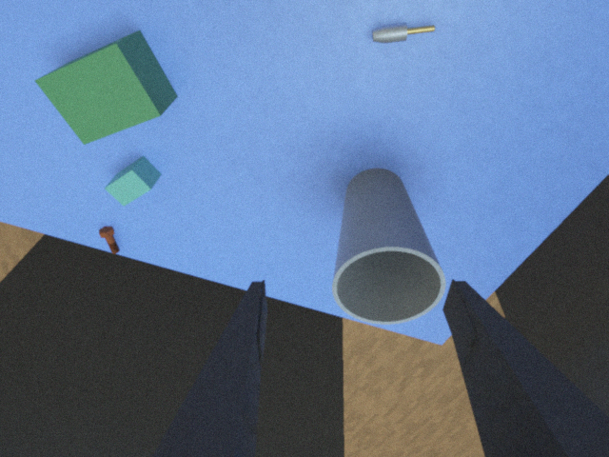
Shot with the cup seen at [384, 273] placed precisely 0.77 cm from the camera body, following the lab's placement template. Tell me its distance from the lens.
0.77 cm can't be right. It looks like about 30.3 cm.

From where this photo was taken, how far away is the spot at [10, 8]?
26.7 cm

